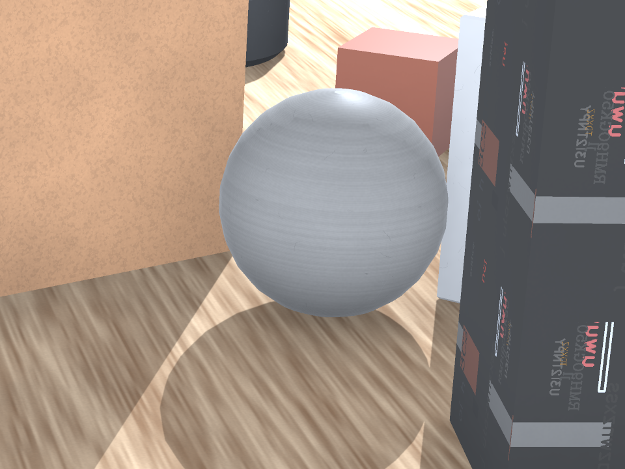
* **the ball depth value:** 0.52 metres
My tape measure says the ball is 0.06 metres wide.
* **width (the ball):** 0.06 metres
